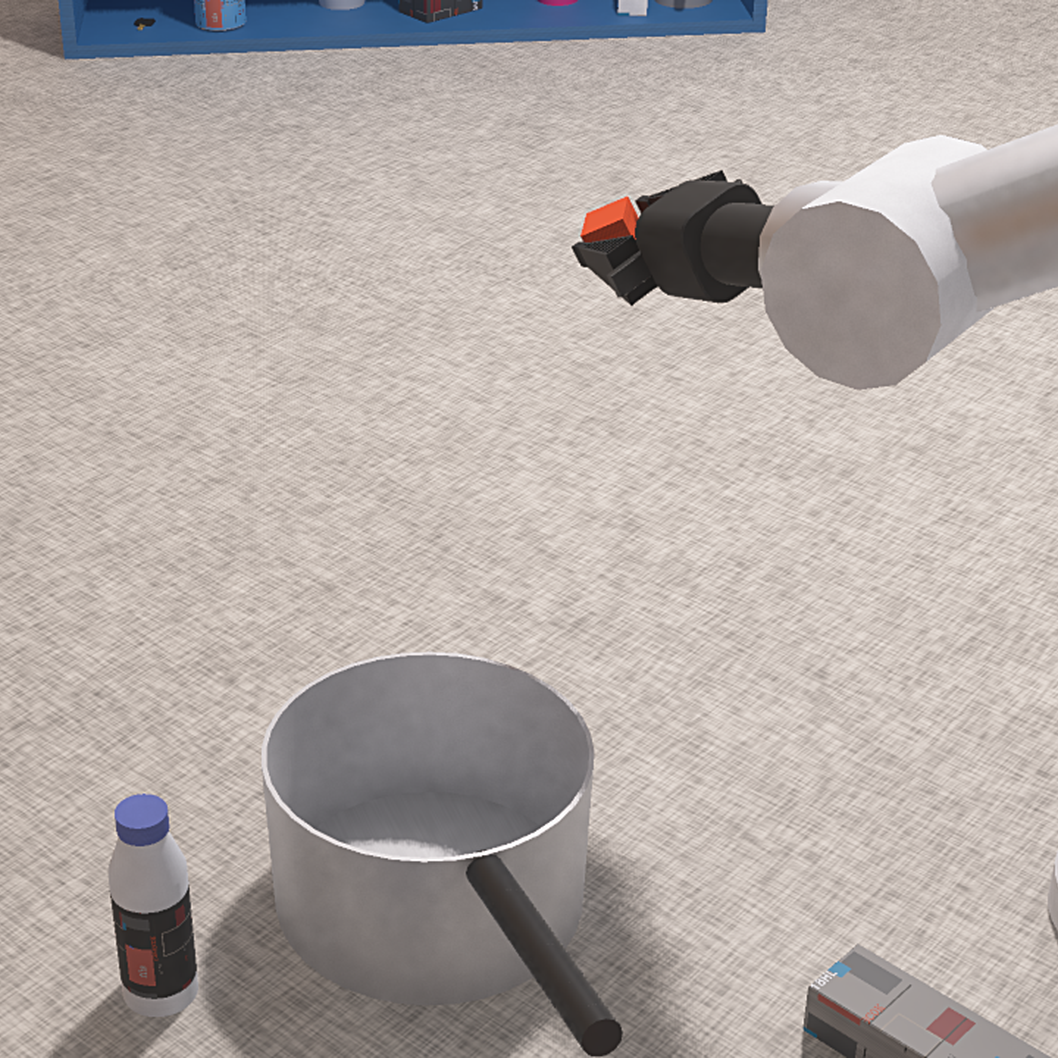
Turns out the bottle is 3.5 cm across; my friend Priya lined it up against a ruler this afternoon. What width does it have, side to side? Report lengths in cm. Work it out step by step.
True size ≈ 3.5 cm (from the question)
So the width is 3.5 cm.
